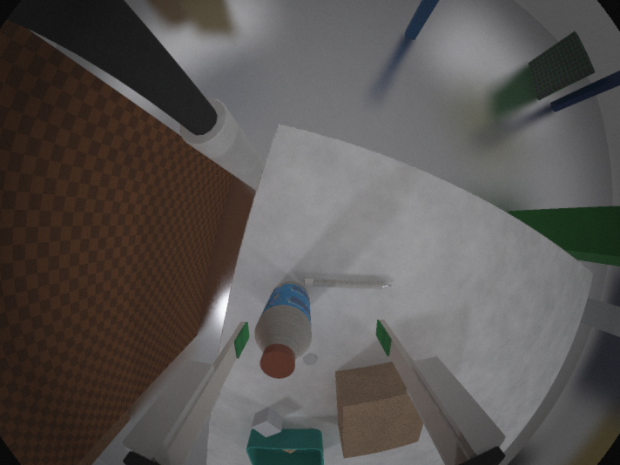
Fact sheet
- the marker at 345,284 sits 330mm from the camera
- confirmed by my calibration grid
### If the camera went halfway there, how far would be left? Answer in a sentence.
That comes to 165mm.

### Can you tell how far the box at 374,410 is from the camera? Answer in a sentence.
The depth is 257mm.

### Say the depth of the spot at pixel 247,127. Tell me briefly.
1099mm from the camera.

